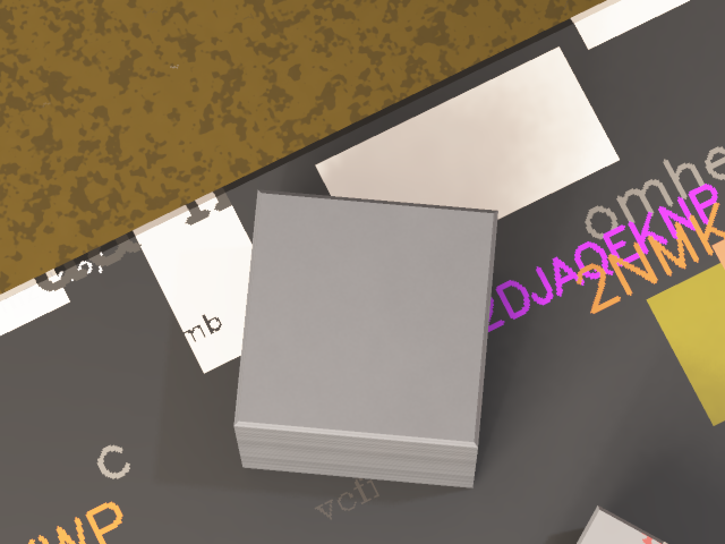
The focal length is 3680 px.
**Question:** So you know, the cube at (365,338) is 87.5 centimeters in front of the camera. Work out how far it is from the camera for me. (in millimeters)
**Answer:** 875 mm

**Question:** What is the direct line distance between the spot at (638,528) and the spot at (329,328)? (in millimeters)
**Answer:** 90 mm

